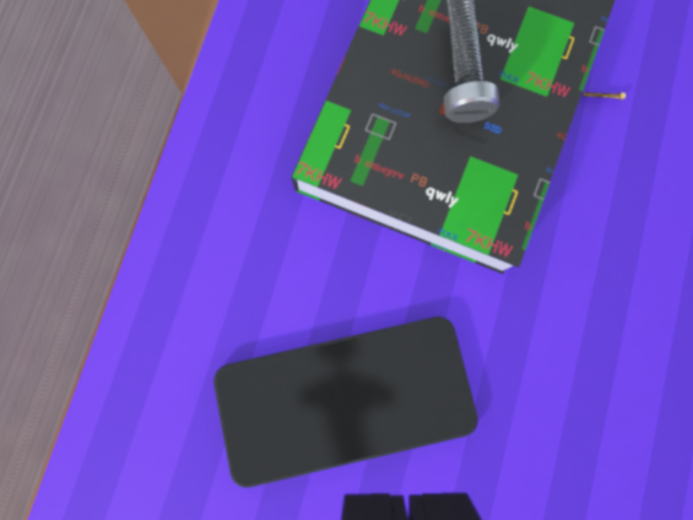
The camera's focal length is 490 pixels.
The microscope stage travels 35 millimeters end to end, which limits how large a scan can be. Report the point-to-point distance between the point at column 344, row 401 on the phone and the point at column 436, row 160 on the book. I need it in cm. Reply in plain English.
About 15.3 centimetres apart.
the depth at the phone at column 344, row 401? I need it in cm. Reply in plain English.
Maybe 29.1 centimetres.
